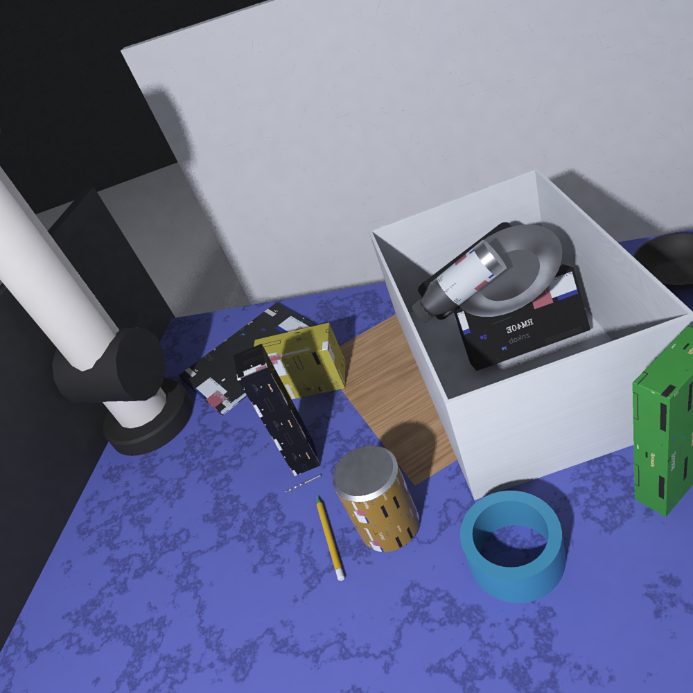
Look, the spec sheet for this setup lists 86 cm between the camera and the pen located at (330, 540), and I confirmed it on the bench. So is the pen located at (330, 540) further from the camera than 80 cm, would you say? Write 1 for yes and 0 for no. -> 1
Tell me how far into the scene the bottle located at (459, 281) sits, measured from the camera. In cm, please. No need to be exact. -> The camera is 91 cm from the bottle located at (459, 281).
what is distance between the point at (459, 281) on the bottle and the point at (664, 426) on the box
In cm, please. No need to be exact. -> Straight line: 36 cm.
